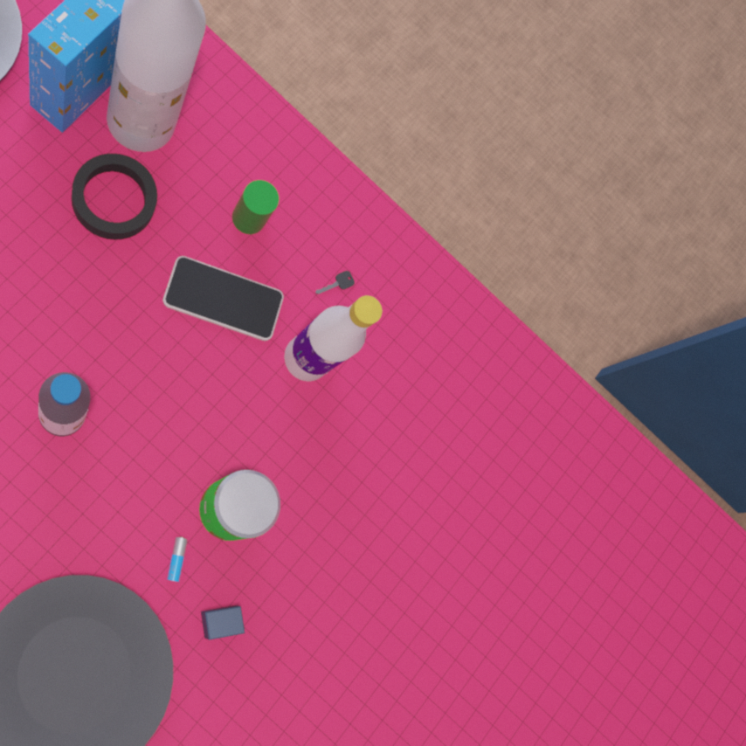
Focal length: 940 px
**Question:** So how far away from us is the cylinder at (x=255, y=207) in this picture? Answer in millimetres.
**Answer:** Estimated at 1137mm.

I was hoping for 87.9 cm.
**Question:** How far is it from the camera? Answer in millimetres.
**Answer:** It's roughly 1137mm from the lens.

